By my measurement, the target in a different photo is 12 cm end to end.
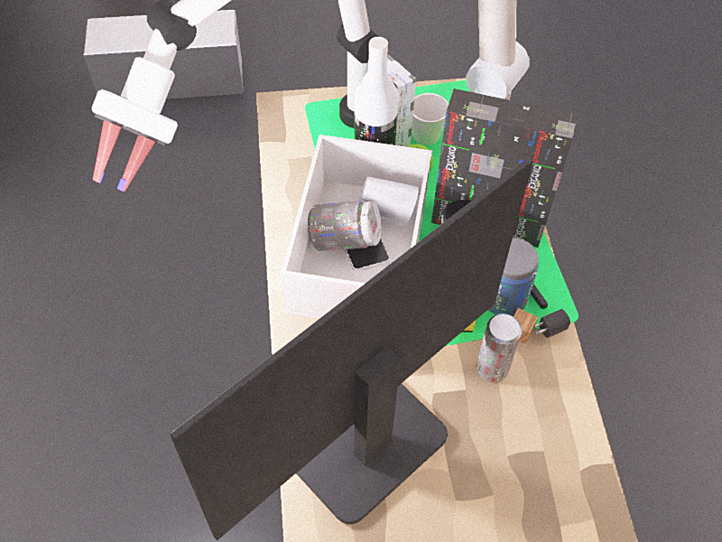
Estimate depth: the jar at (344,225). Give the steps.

Real size ≈ 12.4 cm
Endpoints: (307, 228), (379, 222)
Apparent size = sqrt((379 - 307)^2 + (228 - 222)^2) = 72 px
Focal length ≈ 850 px
Depth = focal length * real size / apparent size = 850 * 12.4 / 72 = 146.4 cm
